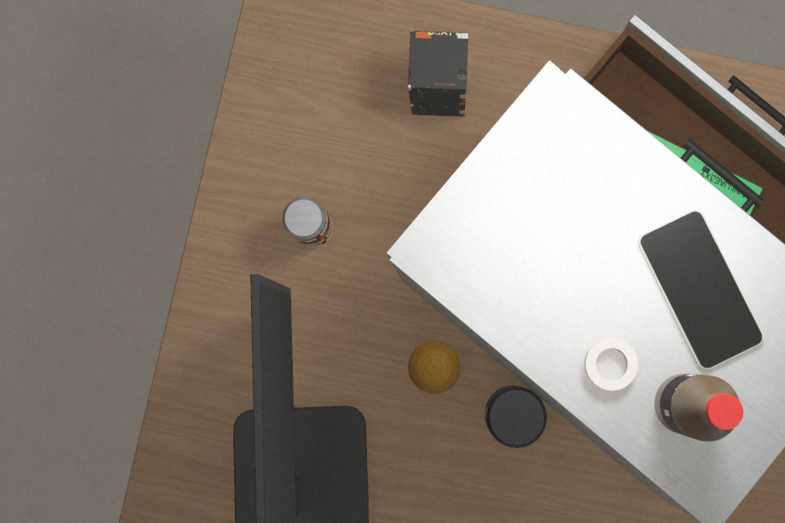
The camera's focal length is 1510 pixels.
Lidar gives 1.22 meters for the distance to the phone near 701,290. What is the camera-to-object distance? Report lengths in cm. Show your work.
Distance = 122.0 cm (given)
No estimate is needed, so the answer is 122.0 cm.
